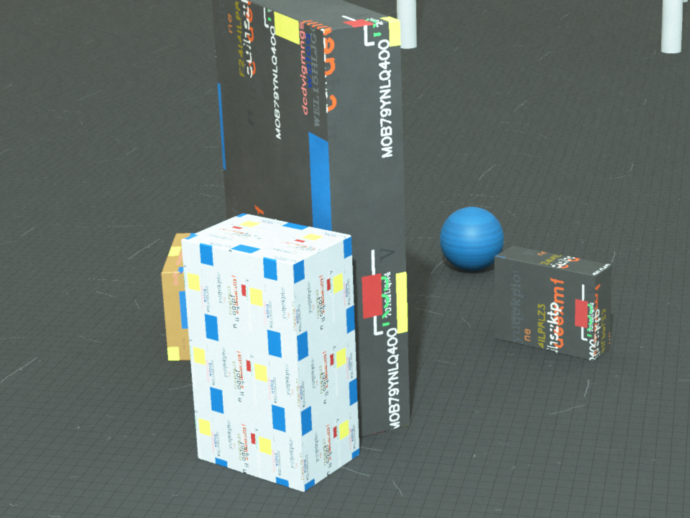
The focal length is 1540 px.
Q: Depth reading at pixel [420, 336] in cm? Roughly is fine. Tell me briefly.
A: 123 centimetres.
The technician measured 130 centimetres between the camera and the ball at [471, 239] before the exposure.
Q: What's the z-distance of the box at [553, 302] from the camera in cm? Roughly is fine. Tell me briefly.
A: It's 115 centimetres away.
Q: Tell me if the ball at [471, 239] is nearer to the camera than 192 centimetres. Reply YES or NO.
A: YES
